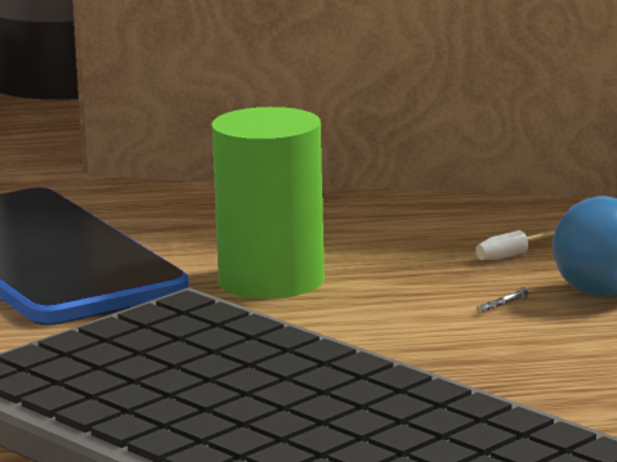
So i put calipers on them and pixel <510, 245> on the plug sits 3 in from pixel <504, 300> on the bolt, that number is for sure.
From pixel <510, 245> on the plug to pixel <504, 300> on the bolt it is 3 in.
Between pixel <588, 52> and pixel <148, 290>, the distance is 13 in.
